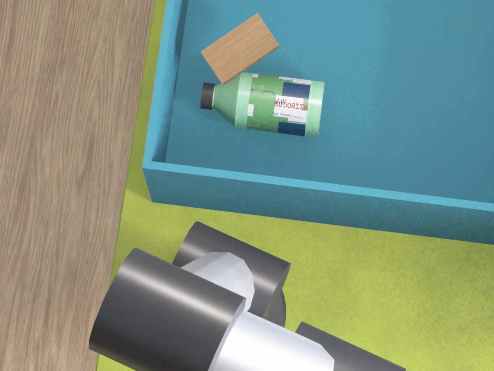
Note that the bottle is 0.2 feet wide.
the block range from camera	6.9 feet
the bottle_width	0.2 feet
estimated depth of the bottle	7 feet
